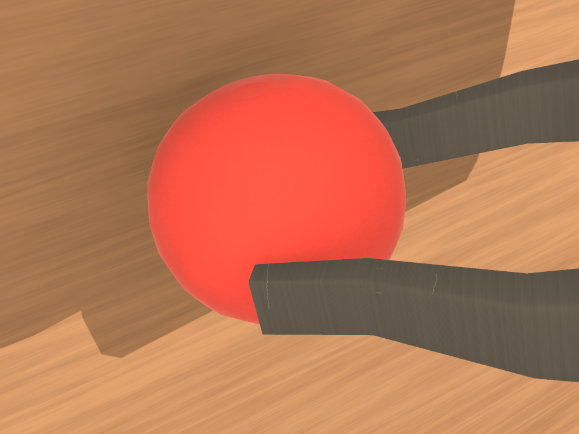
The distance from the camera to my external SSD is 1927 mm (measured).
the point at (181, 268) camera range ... 226 mm
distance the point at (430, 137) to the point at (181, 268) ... 82 mm
